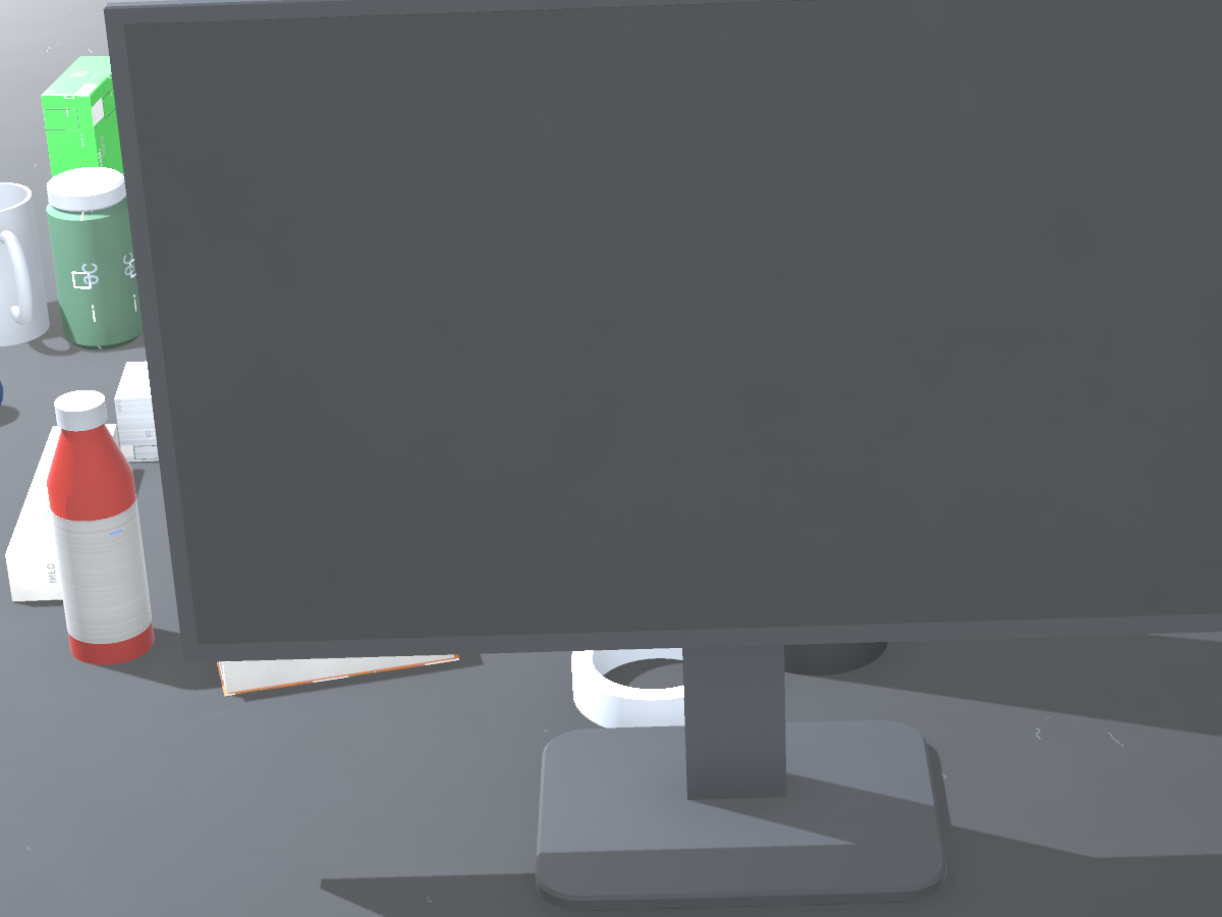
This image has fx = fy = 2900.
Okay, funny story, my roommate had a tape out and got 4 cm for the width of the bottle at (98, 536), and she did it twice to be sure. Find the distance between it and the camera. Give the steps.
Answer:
Actual size ≈ 4.0 cm (given)
Opposite edges: (54, 533), (139, 521)
Size in the image = √((139 - 54)² + (533 - 521)²) = 86 px
Distance = focal length · actual size / size in the image = 2900 · 4.0 / 86 = 134.9 cm
